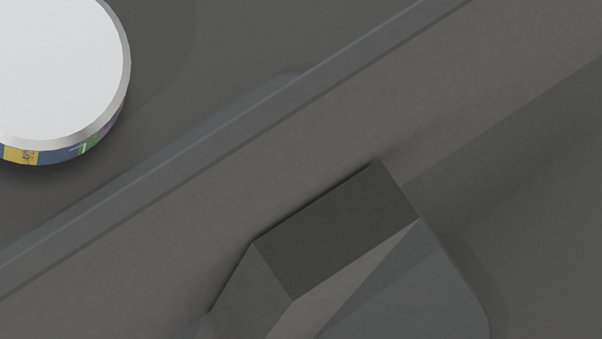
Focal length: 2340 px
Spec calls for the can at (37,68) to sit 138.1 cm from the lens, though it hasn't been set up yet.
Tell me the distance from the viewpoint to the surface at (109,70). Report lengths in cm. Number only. 107.3
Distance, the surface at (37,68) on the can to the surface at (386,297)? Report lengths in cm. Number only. 19.3
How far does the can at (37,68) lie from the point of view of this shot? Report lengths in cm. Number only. 106.8
